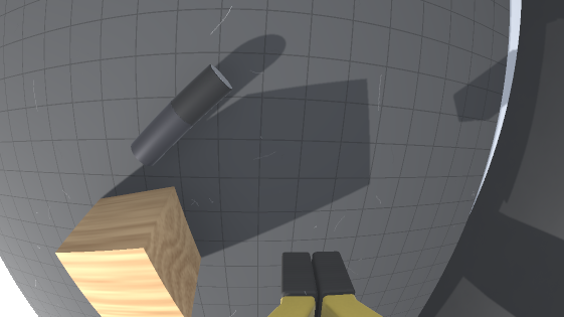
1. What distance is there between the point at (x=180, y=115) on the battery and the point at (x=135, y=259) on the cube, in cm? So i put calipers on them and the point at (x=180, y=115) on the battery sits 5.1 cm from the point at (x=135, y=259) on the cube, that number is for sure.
5.1
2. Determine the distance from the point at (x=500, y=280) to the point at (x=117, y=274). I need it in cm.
48.7
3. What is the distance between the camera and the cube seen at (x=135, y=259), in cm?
7.1
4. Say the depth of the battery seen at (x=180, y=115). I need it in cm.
8.6
